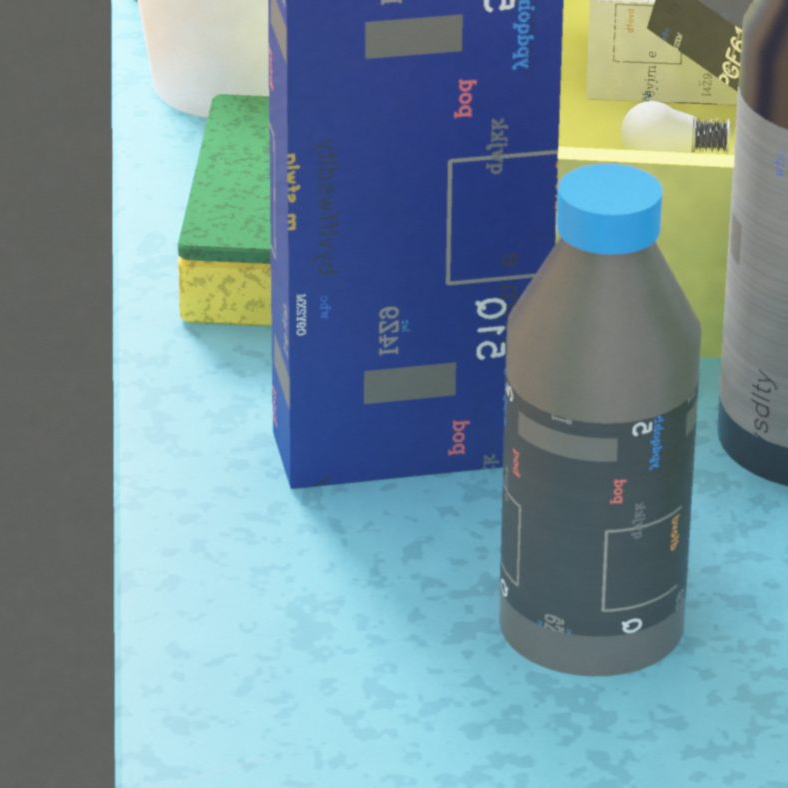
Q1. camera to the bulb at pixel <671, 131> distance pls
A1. The bulb at pixel <671, 131> has a depth from the camera of 141.9 centimeters.

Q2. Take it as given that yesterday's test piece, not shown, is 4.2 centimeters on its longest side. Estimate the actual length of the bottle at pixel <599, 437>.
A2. The overall length of the bottle at pixel <599, 437> works out to 15.9 centimeters.

